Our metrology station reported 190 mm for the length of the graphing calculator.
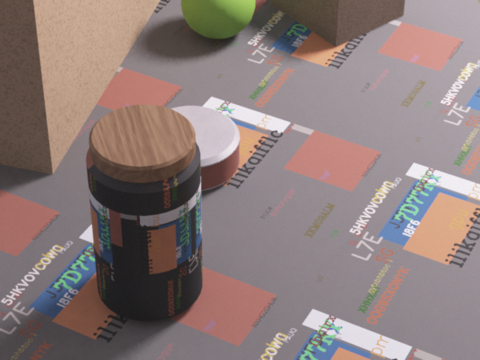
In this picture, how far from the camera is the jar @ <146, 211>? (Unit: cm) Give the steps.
True size ≈ 16.6 cm
Opposite edges: (141, 104), (148, 321)
Size in the image = sqrt((148 - 141)^2 + (321 - 104)^2) = 217 px
Focal length ≈ 1300 px
Depth = focal length * true size / size in the image = 1300 * 16.6 / 217 = 99.4 cm
